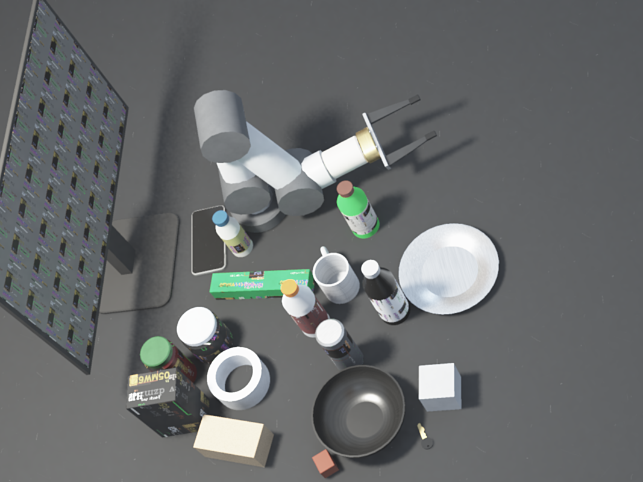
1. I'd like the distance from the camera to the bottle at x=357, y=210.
about 2.13 m
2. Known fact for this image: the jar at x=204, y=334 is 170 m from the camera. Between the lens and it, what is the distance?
About 2.11 m, going by the photo. Is 170 m a typo?
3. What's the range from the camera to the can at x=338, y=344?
about 1.98 m
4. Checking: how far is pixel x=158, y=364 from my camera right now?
about 2.08 m
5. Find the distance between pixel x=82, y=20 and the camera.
about 2.77 m
